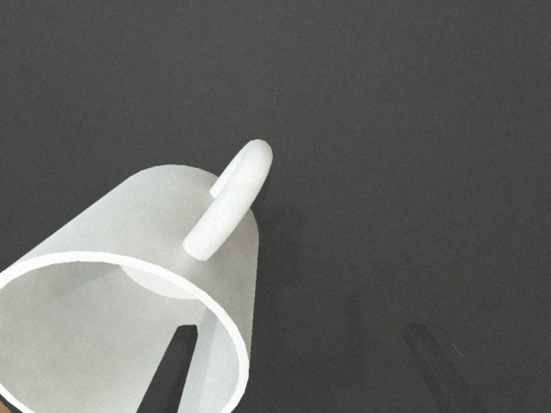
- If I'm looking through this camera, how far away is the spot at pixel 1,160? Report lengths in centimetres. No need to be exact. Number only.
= 15
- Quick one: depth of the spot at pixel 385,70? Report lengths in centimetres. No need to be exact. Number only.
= 14
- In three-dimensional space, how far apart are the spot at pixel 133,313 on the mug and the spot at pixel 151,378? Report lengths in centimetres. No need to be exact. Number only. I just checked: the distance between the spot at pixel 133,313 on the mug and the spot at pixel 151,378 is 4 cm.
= 4
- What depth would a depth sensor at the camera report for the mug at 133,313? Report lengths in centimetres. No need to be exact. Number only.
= 17
